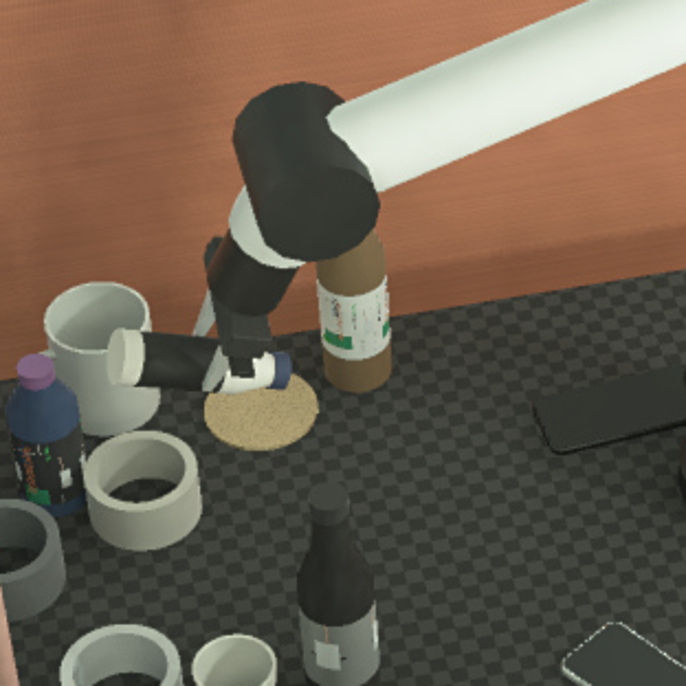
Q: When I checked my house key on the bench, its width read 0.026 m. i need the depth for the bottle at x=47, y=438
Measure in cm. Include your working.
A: True size ≈ 5.8 cm
Edge pixels: (11, 441), (80, 429)
Apparent size = √((80 − 11)² + (441 − 429)²) = 70 px
Focal length ≈ 3420 px
Depth = focal length × true size ÷ apparent size = 3420 × 5.8 ÷ 70 = 283.4 cm
